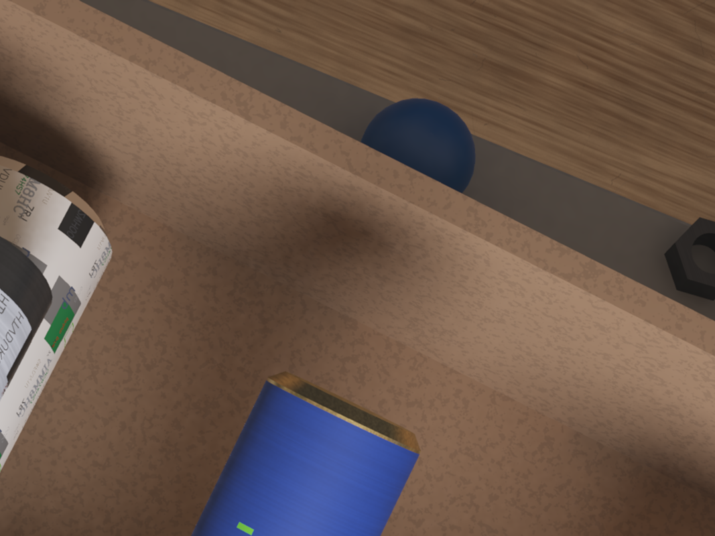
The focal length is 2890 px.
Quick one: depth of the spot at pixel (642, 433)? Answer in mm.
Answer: I'd estimate 1037 mm.
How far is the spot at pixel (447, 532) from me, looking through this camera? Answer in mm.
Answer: I'd say 1039 mm.
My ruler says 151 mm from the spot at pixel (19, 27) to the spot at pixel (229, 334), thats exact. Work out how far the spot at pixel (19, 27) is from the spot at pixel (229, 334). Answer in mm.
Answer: Straight line: 151 mm.
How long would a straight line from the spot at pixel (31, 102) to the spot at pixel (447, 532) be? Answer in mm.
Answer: 213 mm
